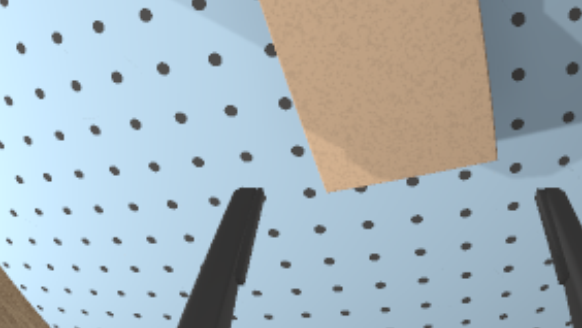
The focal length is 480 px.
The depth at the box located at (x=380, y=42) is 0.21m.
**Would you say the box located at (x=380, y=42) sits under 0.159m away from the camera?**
no

